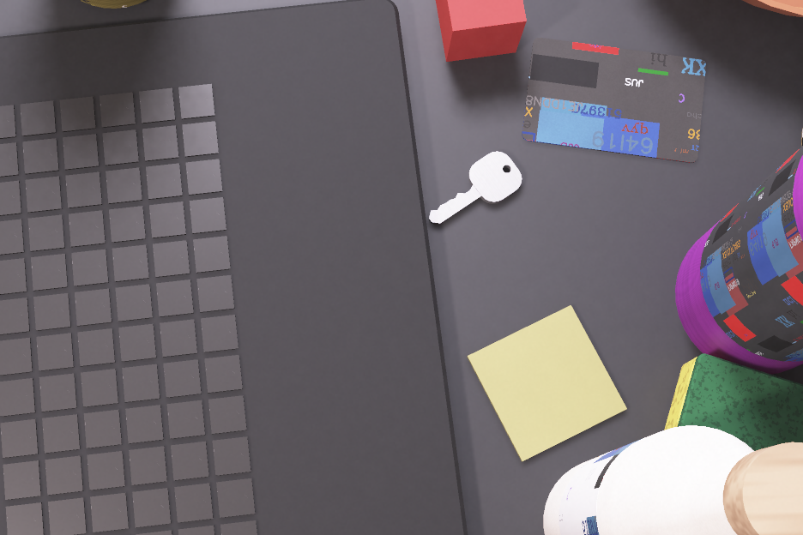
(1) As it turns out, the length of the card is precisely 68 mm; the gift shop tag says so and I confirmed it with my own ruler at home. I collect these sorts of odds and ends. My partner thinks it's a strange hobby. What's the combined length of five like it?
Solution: 340 mm.
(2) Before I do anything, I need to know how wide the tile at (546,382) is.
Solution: Around 44 mm.
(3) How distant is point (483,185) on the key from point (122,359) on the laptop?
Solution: Around 151 mm.
